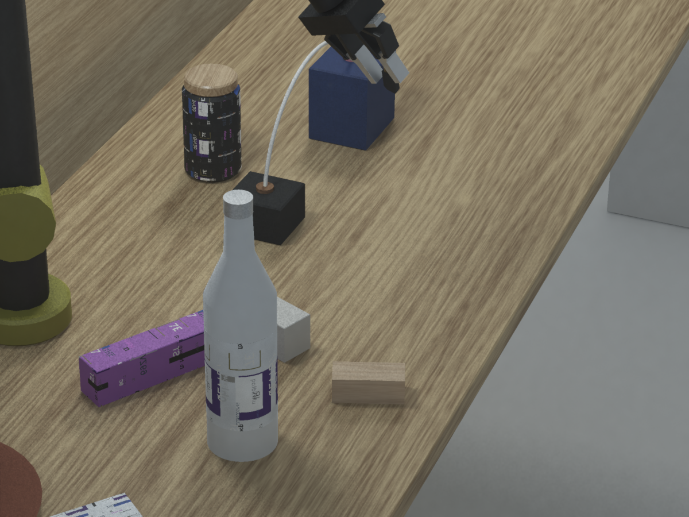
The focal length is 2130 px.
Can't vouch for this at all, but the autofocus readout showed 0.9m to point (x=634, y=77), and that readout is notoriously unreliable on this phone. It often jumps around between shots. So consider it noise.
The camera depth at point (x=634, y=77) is 3m.
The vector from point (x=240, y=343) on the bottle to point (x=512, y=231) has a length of 0.6m.
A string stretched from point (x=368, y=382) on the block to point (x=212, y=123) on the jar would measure 0.5m.
